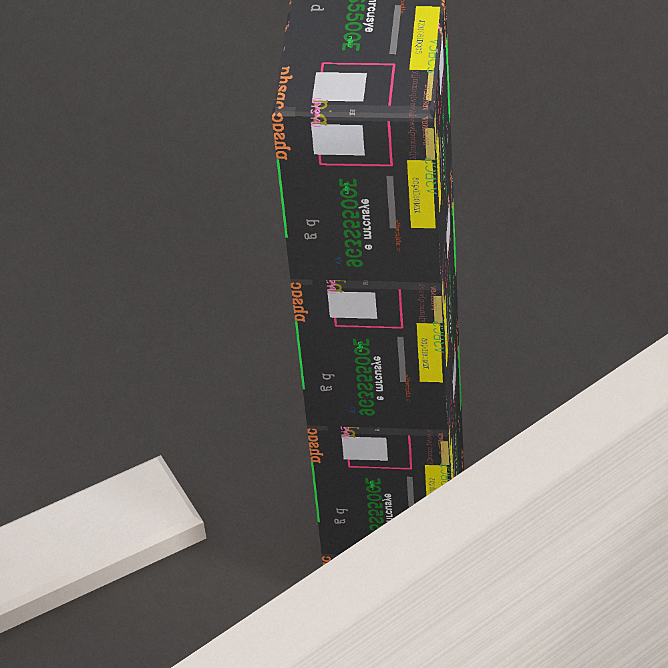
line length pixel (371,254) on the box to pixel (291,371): 0.177 m
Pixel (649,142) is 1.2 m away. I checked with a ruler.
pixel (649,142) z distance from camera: 1.2 m
